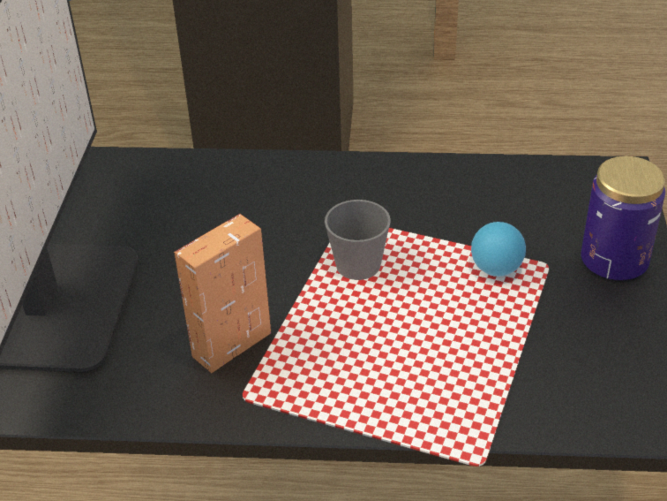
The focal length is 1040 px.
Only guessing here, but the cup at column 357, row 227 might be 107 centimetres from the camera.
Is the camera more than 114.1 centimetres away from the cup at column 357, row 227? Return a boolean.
True
